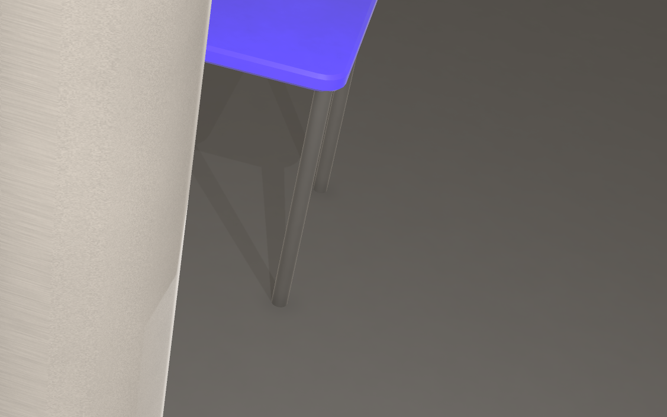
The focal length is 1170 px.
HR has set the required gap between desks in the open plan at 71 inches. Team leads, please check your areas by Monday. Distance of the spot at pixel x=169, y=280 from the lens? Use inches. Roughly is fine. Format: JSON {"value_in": 16}
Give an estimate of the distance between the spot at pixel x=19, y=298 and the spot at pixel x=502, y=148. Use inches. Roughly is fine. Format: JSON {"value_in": 91}
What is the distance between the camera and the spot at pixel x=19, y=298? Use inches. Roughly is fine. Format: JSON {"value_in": 15}
